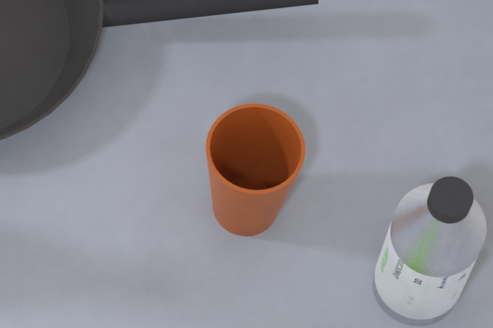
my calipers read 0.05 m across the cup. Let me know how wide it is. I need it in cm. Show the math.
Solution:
Physical size = 5.0 cm (given)
So the width is 5.0 cm.
